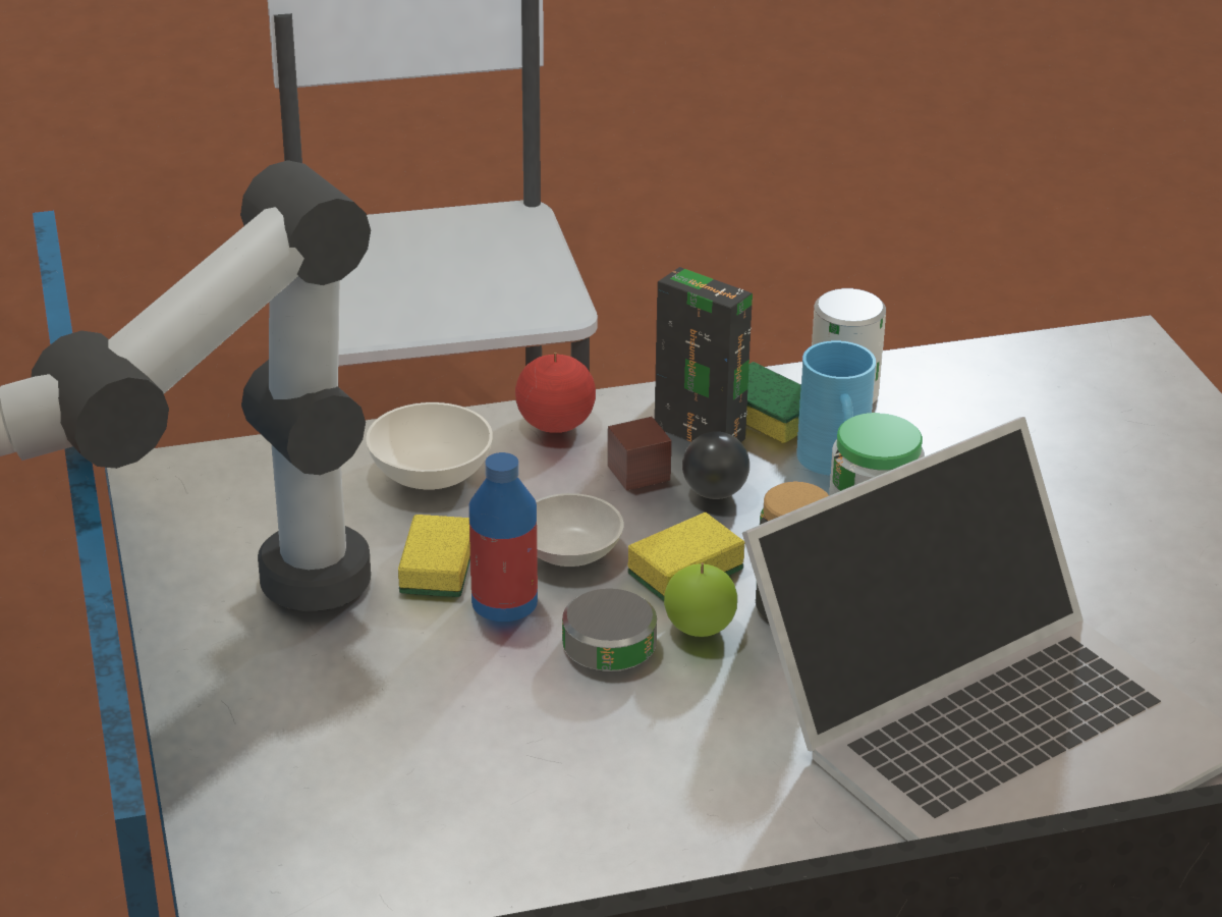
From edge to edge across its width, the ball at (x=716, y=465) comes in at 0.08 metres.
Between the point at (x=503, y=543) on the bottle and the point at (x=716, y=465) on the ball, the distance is 0.33 metres.
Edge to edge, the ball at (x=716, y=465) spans 0.08 metres.
